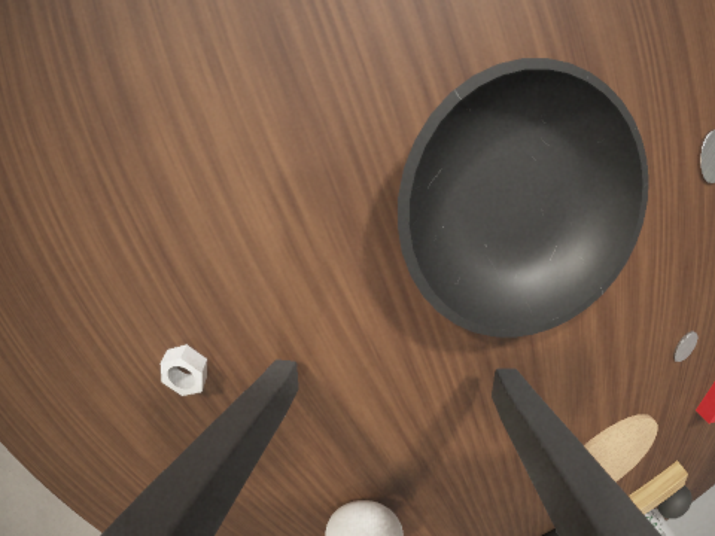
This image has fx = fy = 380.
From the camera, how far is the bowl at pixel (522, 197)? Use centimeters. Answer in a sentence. Measured from the camera, the bowl at pixel (522, 197) is 11cm away.
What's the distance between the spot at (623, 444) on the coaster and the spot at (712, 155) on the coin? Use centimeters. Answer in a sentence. Between the spot at (623, 444) on the coaster and the spot at (712, 155) on the coin, the distance is 18.4cm.
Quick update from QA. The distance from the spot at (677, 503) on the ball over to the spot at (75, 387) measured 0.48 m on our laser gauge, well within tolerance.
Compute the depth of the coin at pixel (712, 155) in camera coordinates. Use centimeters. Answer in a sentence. The distance between the lens and the coin at pixel (712, 155) is 10.8cm.
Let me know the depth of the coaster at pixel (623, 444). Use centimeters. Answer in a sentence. The range from the camera to the coaster at pixel (623, 444) is 18.2cm.
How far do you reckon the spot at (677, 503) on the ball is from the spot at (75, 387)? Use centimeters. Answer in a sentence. The spot at (677, 503) on the ball and the spot at (75, 387) are 48cm apart.
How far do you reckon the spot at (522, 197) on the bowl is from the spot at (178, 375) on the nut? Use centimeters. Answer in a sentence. A straight line from the spot at (522, 197) on the bowl to the spot at (178, 375) on the nut would be 13.8cm long.
